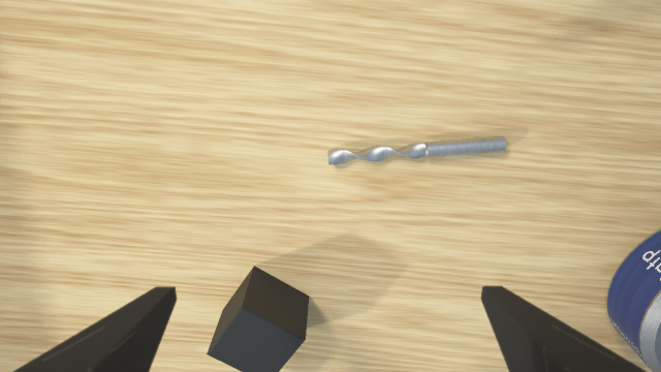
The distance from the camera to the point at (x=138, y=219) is 214 millimetres.
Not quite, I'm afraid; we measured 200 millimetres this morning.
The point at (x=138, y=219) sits 200 millimetres from the camera.
